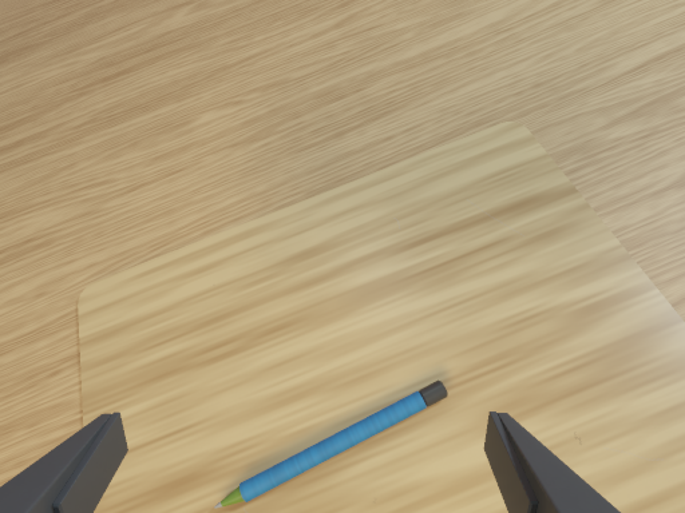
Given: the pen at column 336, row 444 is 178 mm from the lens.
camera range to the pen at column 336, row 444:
178 mm
